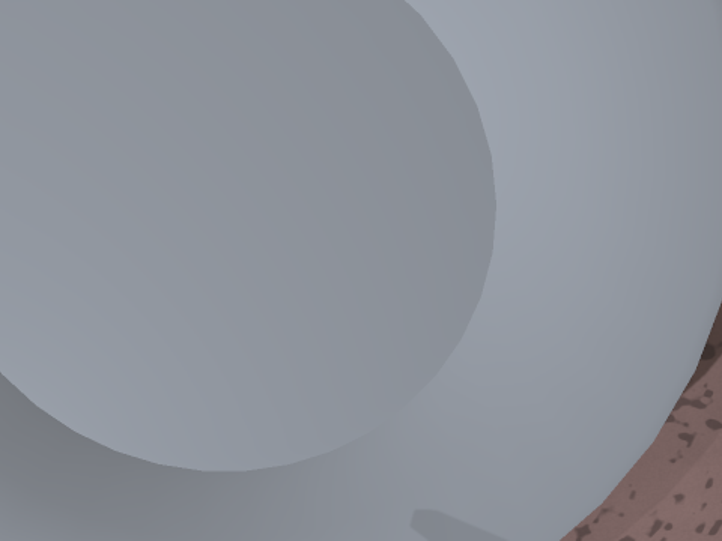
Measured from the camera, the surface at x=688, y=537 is 207 mm away.
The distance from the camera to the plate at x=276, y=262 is 172 mm.
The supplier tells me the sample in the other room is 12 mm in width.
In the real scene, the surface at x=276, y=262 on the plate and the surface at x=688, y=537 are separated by 142 mm, point to point.
